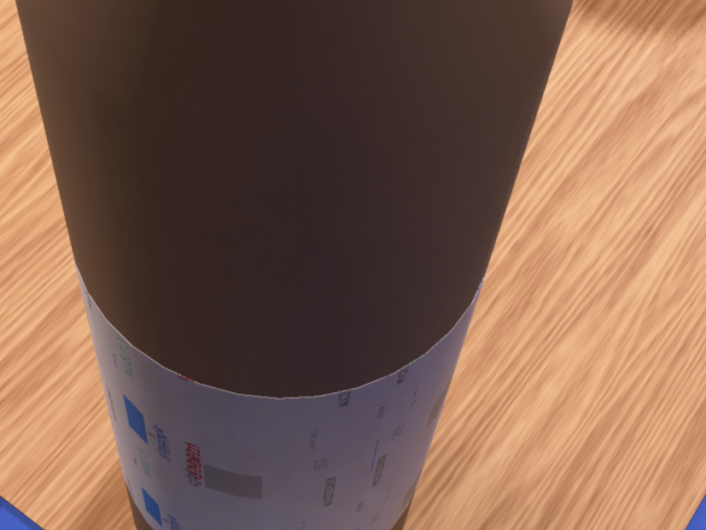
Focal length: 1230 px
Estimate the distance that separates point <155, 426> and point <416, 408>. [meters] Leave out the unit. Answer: 0.056
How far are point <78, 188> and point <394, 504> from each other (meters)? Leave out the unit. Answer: 0.151
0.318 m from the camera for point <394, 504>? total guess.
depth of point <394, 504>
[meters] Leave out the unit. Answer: 0.319
